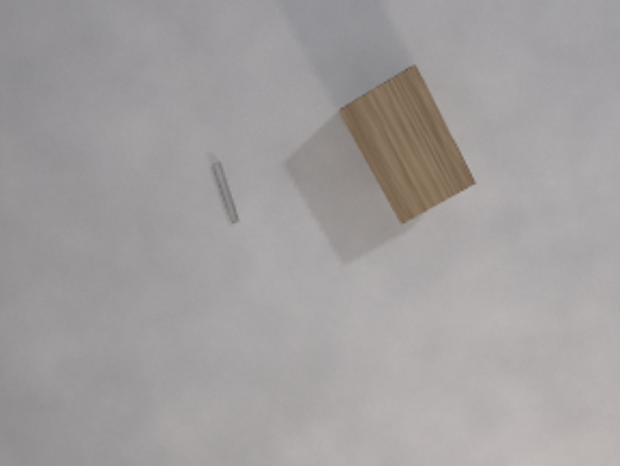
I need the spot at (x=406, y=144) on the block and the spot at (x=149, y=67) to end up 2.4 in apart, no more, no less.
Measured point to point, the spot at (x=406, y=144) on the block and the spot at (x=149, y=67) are 5.5 in apart.
